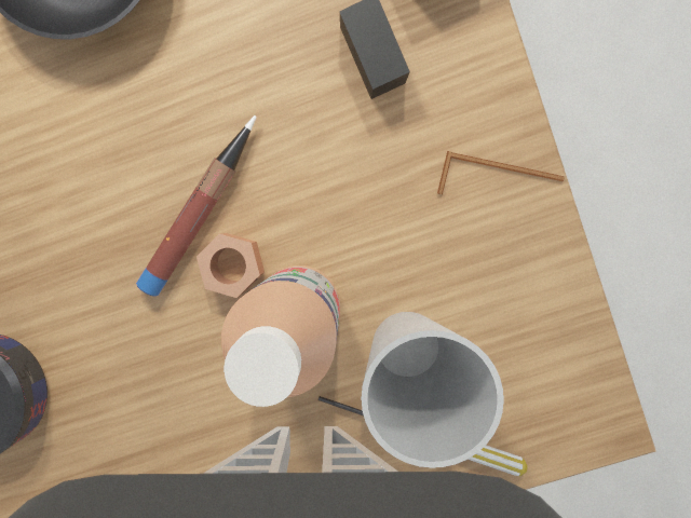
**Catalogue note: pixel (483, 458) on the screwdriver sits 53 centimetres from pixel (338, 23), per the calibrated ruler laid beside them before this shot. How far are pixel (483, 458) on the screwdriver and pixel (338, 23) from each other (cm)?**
53 centimetres

